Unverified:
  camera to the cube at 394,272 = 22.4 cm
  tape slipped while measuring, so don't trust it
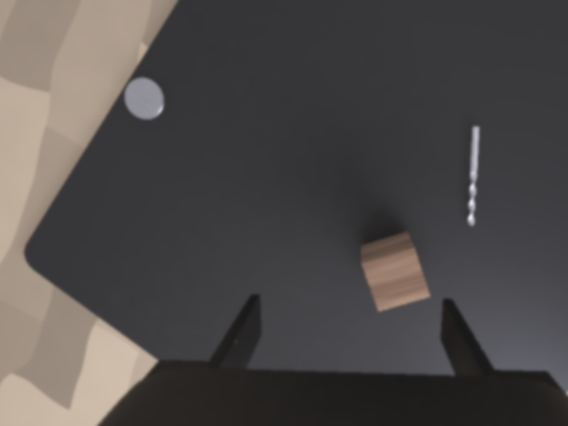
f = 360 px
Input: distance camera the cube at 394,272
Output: Close to 17.6 cm.
